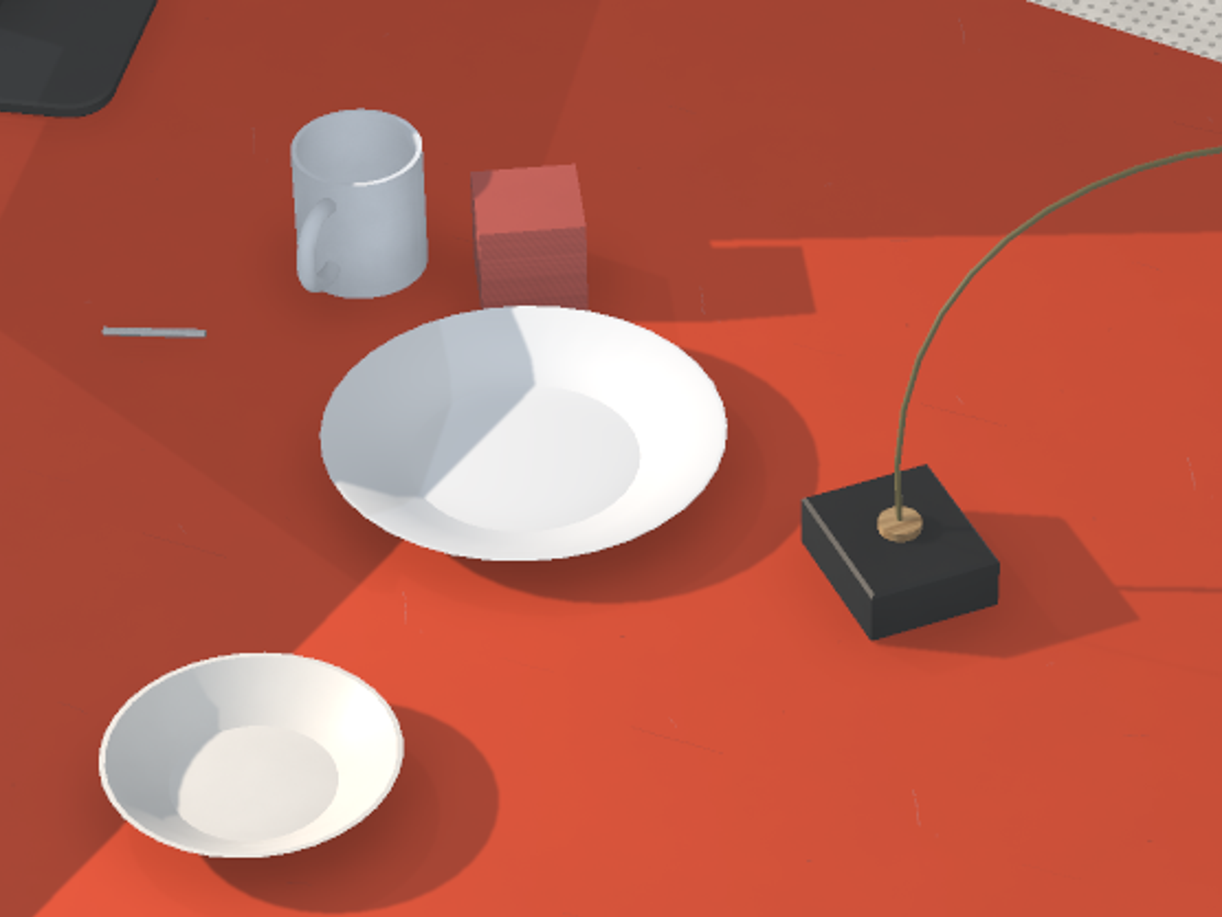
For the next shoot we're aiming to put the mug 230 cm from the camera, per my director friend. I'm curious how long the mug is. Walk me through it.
Distance from the camera ~ 291.6 cm
Edges: (354, 110), (364, 296)
Apparent span = sqrt((364 - 354)**2 + (296 - 110)**2) = 186 px
Focal length ~ 5090 px
Physical span = distance from the camera * apparent span / focal length = 291.6 * 186 / 5090 = 10.7 cm
